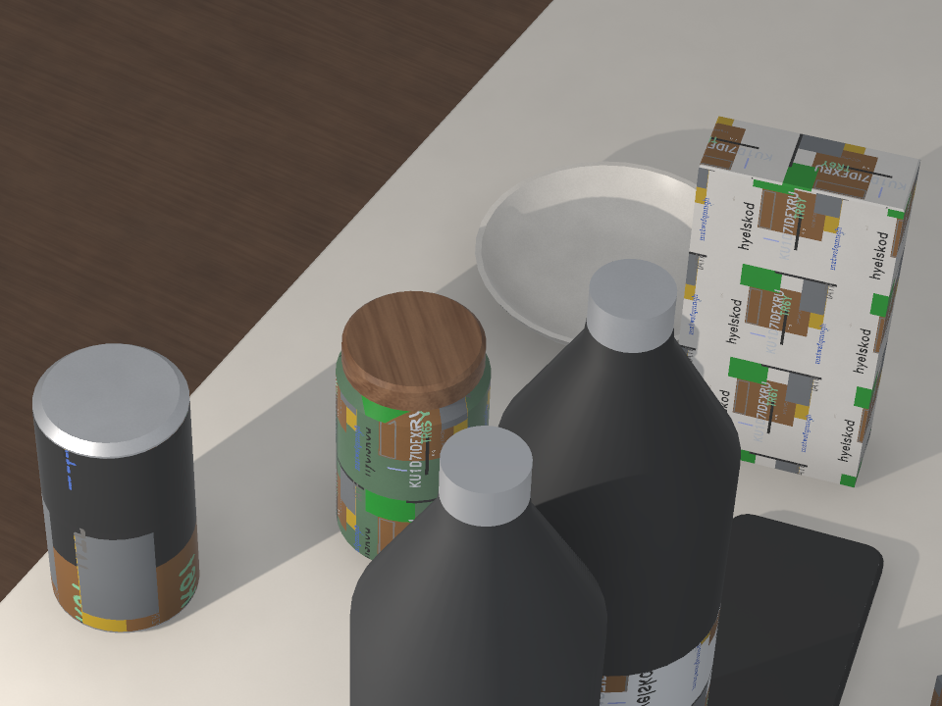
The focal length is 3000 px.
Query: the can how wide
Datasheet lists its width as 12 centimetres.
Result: 12 centimetres
